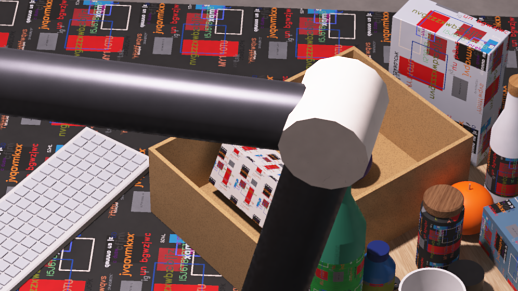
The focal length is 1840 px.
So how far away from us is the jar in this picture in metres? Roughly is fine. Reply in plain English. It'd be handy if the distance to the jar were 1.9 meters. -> Roughly 2.5 meters.
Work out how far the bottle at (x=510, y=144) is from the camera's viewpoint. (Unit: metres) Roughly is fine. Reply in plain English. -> Its depth is about 2.6 meters.
